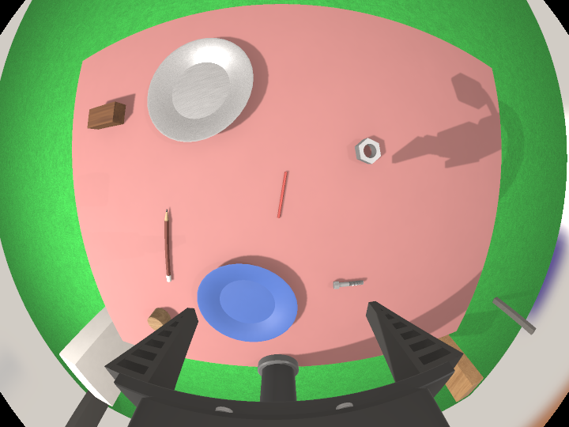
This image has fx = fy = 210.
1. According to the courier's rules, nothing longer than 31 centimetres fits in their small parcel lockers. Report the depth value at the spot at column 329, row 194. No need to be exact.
29 centimetres
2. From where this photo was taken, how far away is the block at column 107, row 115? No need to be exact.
23 centimetres
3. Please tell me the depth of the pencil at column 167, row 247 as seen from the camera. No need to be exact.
30 centimetres
